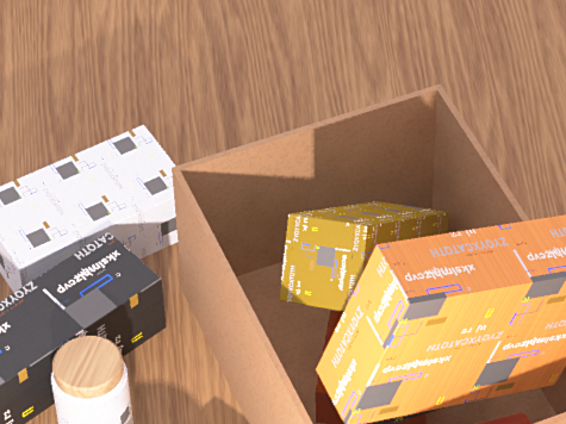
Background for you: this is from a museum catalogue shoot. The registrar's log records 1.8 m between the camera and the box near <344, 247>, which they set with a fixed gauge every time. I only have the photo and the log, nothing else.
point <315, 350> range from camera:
1.96 m
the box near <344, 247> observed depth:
1.8 m
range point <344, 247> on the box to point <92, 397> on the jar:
0.24 m
